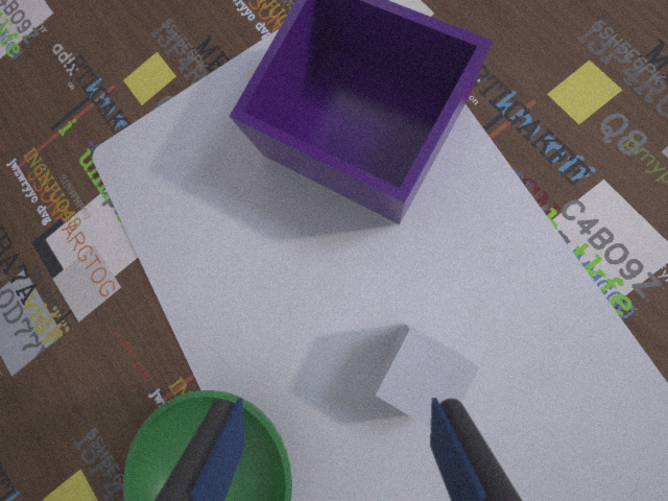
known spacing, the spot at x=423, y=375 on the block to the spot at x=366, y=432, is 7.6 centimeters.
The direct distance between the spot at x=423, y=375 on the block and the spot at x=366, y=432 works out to 7.6 centimeters.
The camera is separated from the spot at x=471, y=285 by 25.5 centimeters.
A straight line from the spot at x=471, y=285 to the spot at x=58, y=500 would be 36 centimeters long.
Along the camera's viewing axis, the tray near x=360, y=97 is 28 centimeters out.
